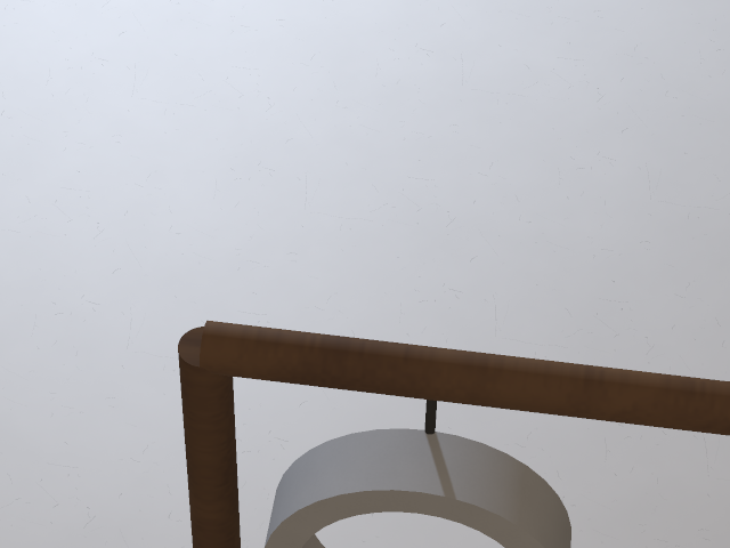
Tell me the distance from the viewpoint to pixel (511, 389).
About 25 inches
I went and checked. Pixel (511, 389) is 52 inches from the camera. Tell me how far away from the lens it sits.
52 inches
